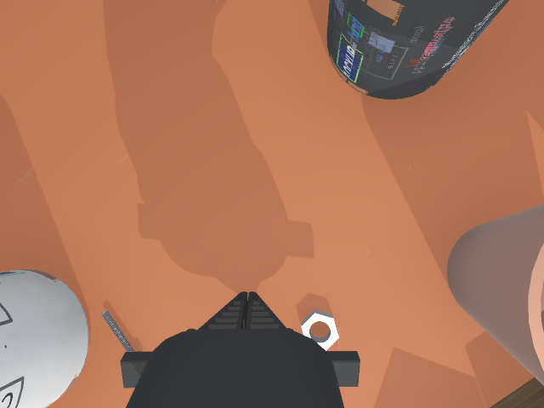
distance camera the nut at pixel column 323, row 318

The depth is 6.8 inches.

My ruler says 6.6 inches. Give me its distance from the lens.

Depth: 6.6 inches.

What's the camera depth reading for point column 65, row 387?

The camera is 6.9 inches from point column 65, row 387.

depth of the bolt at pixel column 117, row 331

The depth is 7.2 inches.

